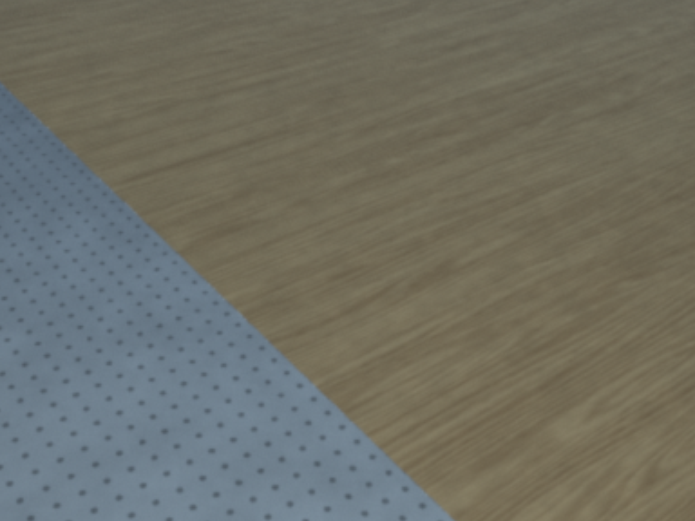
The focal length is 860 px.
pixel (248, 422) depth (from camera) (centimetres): 57.2
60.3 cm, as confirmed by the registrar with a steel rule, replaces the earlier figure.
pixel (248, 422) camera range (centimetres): 60.3
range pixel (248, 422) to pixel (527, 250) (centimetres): 151
